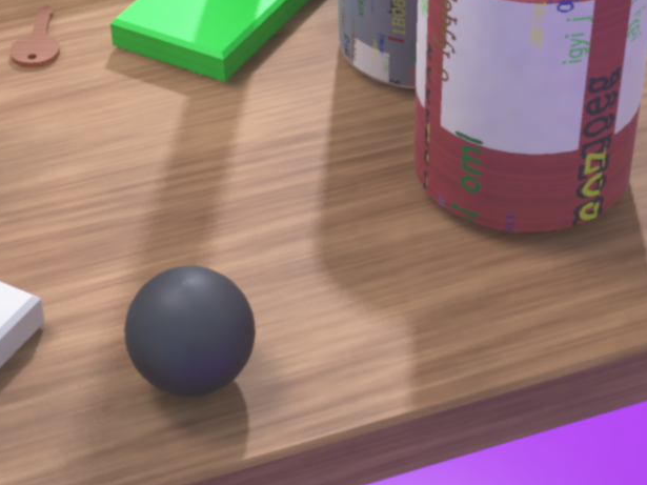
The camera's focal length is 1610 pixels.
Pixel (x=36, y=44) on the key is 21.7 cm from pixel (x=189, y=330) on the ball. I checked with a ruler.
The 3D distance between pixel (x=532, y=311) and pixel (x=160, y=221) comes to 13.8 cm.
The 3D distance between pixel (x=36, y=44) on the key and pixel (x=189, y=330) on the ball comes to 21.7 cm.
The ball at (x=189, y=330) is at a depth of 48.5 cm.
